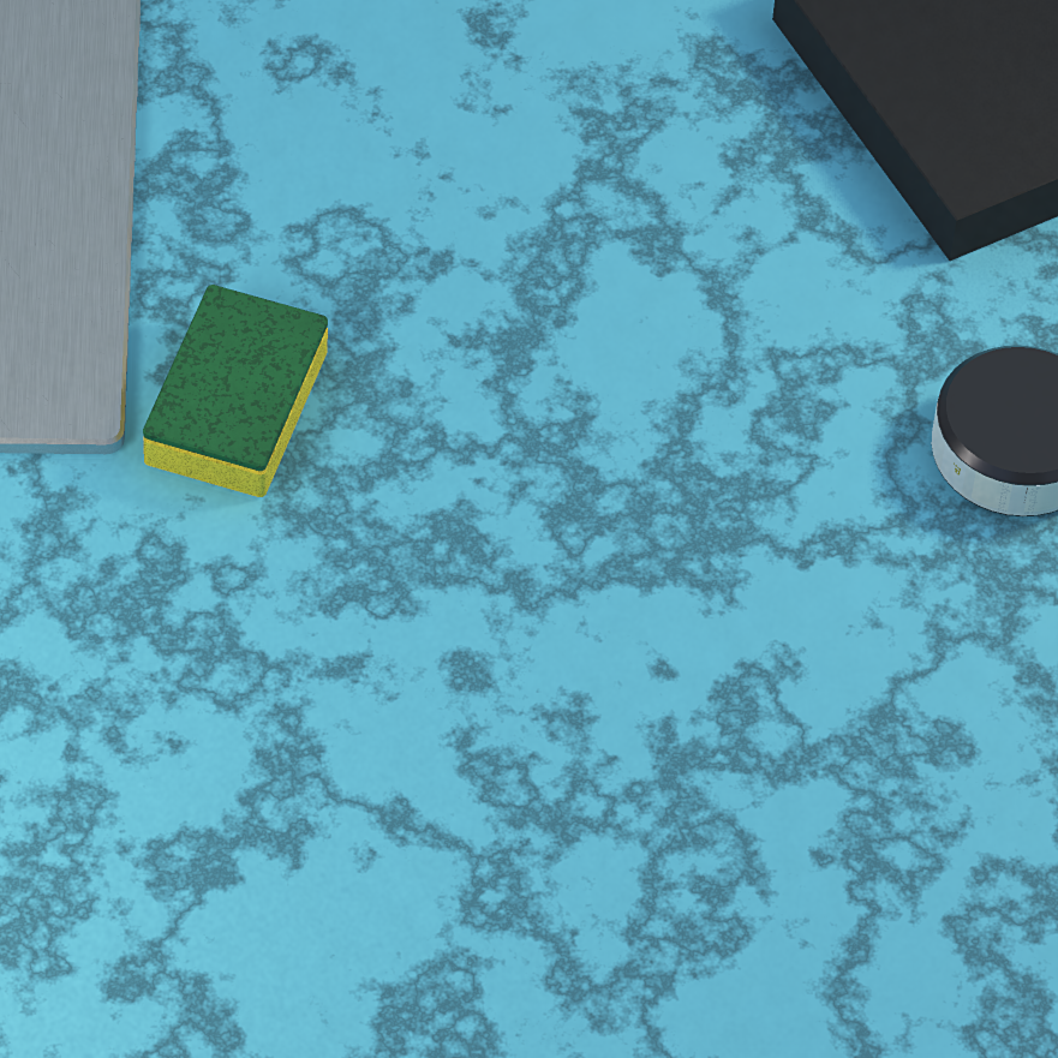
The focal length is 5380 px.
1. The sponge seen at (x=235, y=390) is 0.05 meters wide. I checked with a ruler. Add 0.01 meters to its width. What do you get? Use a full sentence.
It works out to 0.06 meters.
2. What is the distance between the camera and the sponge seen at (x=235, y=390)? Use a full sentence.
The camera is separated from the sponge seen at (x=235, y=390) by 1.96 meters.
